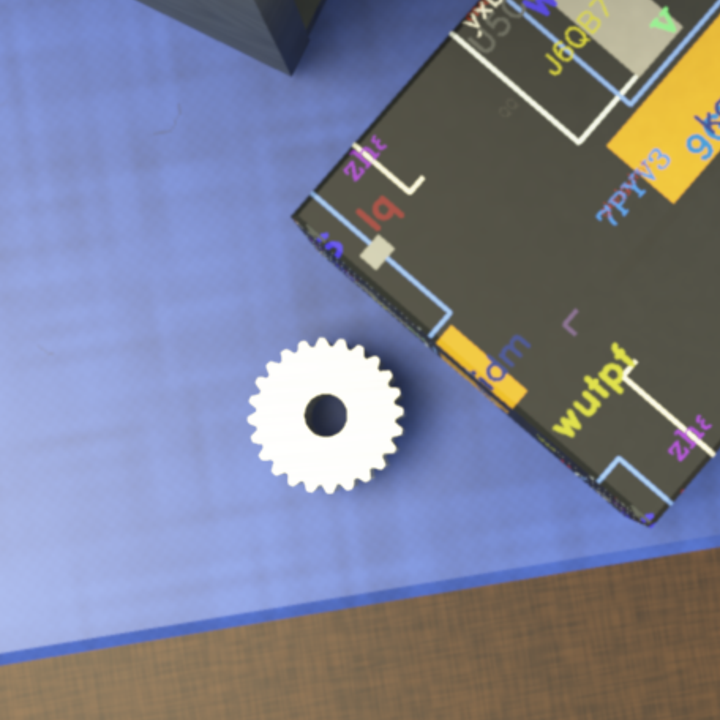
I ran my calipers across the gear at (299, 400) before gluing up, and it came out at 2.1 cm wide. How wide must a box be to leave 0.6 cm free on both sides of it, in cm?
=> 3.3 cm
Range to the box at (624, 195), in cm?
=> 34 cm
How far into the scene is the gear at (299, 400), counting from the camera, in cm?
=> 38.1 cm
